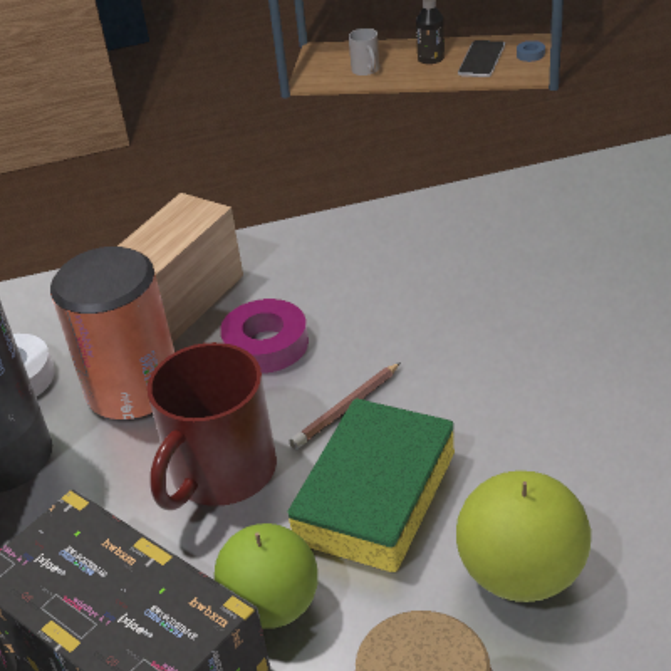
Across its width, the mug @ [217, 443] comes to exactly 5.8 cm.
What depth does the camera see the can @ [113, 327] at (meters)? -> ~0.612 m
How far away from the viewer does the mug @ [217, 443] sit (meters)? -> ~0.572 m
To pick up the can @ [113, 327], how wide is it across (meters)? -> ~0.057 m
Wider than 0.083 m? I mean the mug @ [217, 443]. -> No
